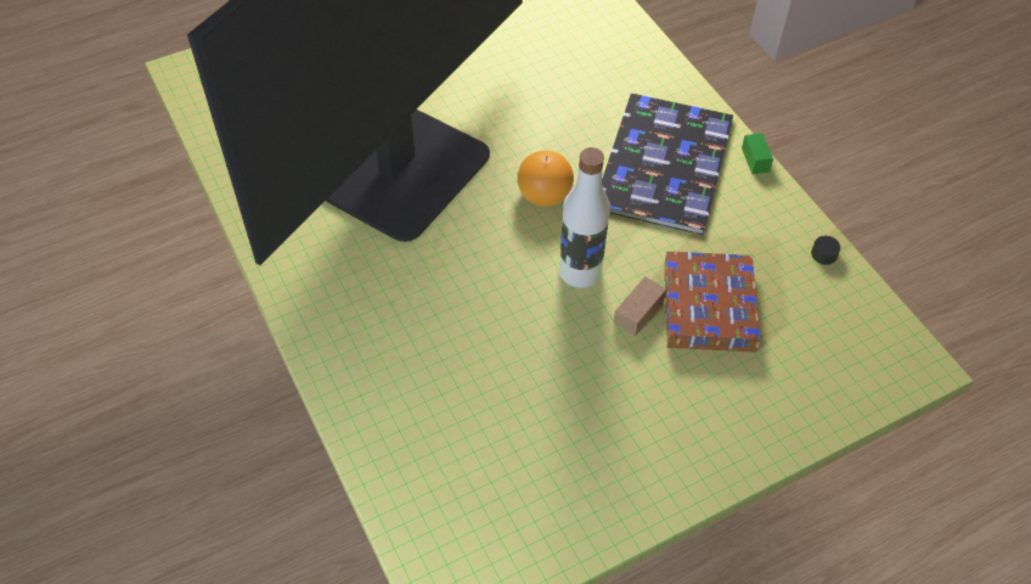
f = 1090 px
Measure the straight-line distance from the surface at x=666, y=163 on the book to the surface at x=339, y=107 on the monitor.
0.51 m
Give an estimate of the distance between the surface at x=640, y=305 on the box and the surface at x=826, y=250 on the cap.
0.29 m
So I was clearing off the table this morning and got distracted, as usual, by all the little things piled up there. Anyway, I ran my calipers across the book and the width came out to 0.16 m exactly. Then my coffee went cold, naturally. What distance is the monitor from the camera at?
1.35 m
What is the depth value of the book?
1.6 m
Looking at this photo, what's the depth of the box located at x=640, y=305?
1.43 m
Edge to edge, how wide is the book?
0.16 m
